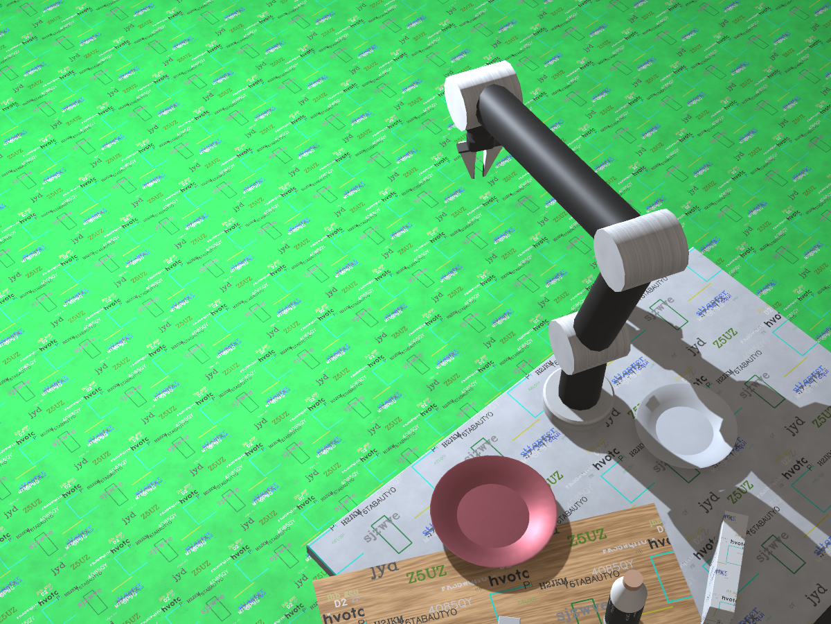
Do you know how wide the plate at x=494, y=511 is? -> about 0.7 feet
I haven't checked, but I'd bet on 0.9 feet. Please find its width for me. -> about 0.7 feet
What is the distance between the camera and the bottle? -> about 7.5 feet
